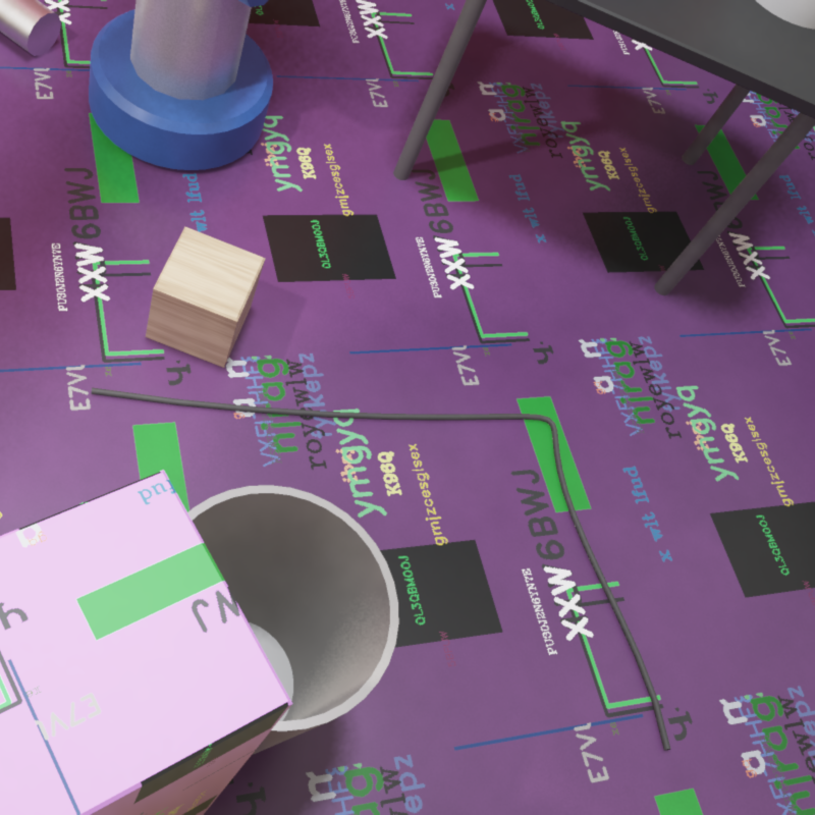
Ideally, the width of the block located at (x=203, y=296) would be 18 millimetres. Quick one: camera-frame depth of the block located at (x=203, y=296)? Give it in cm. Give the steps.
True size ≈ 4.4 cm
Edges: (159, 279), (247, 314)
Size in the image = sqrt((247 - 159)^2 + (314 - 279)^2) = 95 px
Focal length ≈ 1030 px
Distance = focal length * true size / size in the image = 1030 * 4.4 / 95 = 47.7 cm
